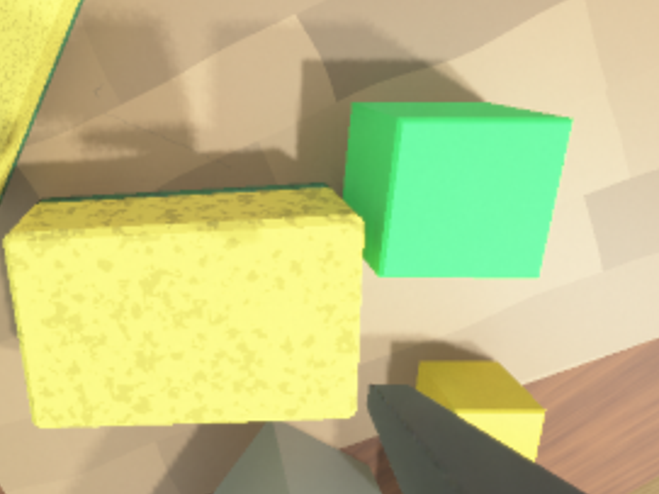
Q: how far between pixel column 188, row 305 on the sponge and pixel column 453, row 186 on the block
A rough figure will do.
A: roughly 7 centimeters
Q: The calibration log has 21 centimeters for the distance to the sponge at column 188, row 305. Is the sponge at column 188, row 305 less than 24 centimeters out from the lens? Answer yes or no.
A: yes
